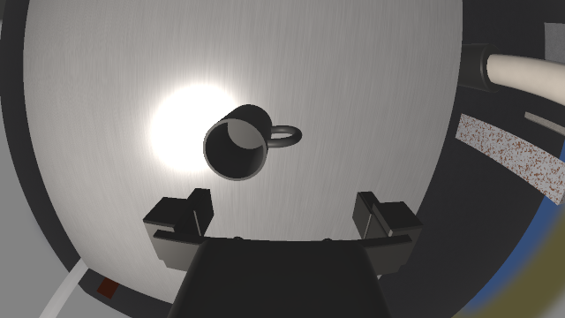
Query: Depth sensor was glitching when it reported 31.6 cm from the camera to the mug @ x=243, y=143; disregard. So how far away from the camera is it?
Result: 28.7 cm
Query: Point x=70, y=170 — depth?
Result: 32.1 cm
